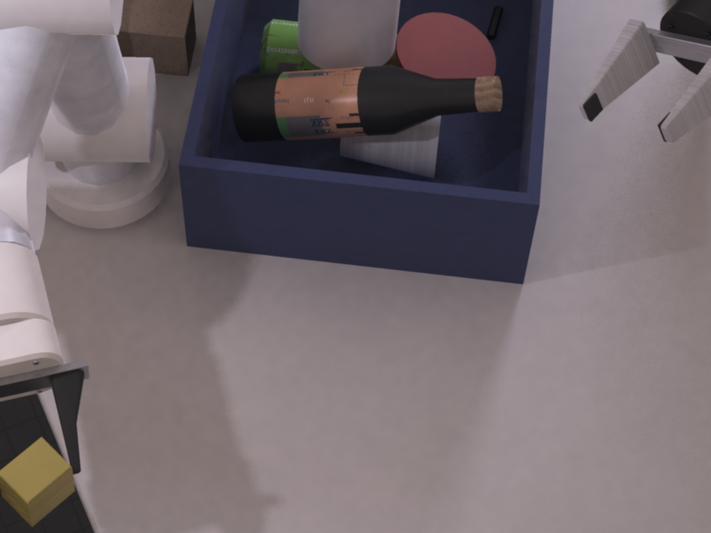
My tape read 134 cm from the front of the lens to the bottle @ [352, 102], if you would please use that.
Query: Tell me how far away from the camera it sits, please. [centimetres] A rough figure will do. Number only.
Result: 134
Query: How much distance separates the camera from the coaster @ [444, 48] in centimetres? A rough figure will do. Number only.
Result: 143
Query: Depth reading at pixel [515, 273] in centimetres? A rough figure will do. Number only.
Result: 138
